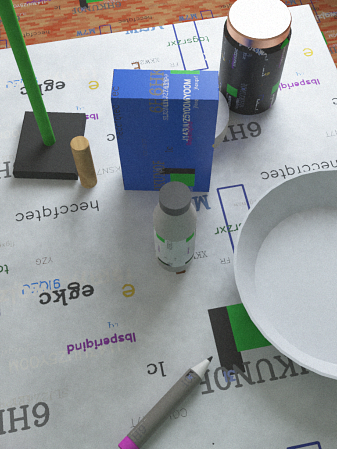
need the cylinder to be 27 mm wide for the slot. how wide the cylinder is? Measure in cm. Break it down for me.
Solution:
Distance ≈ 64.0 cm
Edges: (75, 164), (92, 160)
Size in pixels = sqrt((92 - 75)^2 + (164 - 160)^2) = 17 px
Focal length ≈ 570 px
Real size = distance * size in pixels / focal length = 64.0 * 17 / 570 = 1.9 cm
